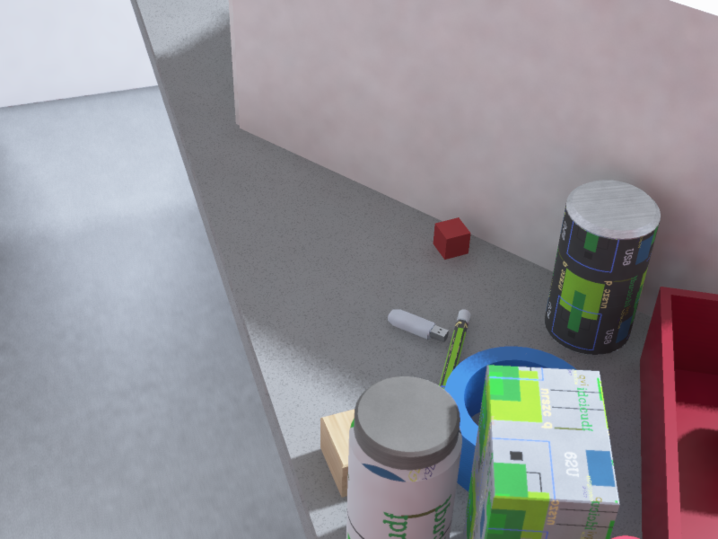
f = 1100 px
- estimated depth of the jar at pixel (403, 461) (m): 0.591
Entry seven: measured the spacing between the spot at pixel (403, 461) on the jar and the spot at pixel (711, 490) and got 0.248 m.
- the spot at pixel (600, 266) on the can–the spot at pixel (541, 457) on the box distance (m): 0.234
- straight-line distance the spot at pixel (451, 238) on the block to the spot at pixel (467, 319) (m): 0.079
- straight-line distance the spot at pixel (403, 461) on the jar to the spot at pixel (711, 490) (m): 0.248
